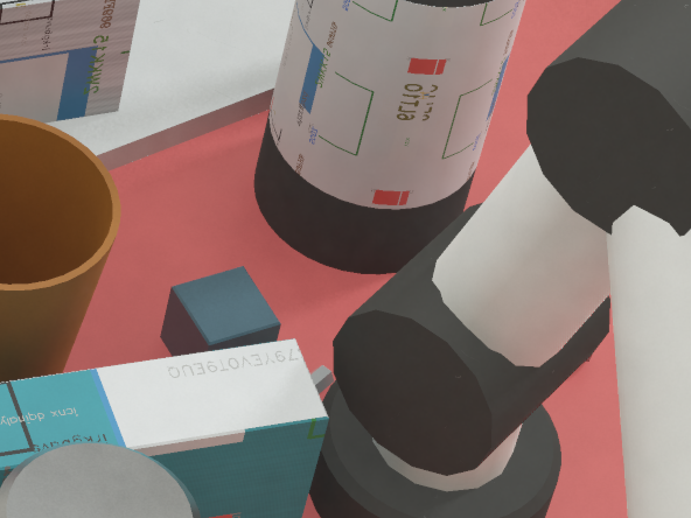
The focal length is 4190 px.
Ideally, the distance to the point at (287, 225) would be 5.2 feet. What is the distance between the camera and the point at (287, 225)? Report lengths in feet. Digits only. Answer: 5.6
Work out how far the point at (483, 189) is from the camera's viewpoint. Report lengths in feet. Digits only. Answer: 5.8
